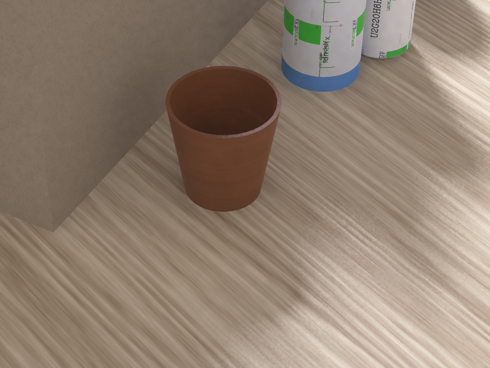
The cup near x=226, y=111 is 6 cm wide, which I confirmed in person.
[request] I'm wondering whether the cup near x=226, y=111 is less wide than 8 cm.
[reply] yes
